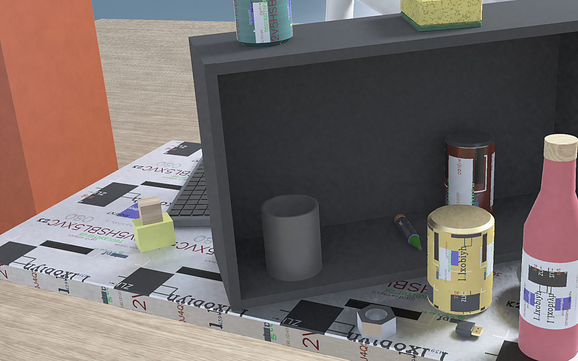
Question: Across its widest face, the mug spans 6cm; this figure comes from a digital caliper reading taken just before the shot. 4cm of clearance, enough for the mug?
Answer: no

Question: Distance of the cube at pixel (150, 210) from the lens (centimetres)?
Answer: 92.8cm

